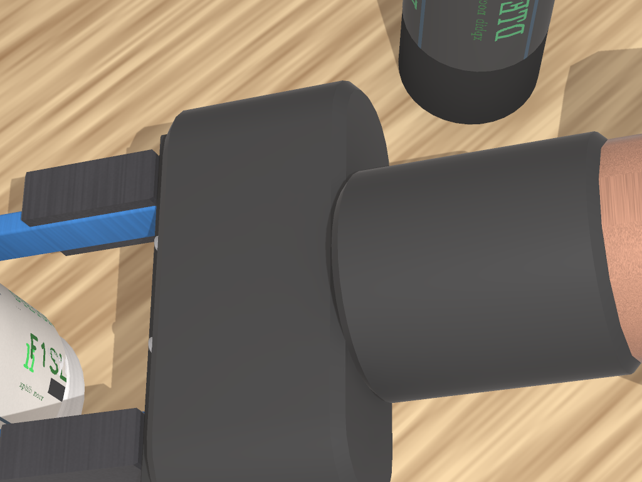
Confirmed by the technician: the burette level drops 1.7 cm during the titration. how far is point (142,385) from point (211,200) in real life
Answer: 15.1 cm.
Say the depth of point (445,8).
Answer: 63.4 cm.
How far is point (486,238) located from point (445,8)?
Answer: 19.2 cm.
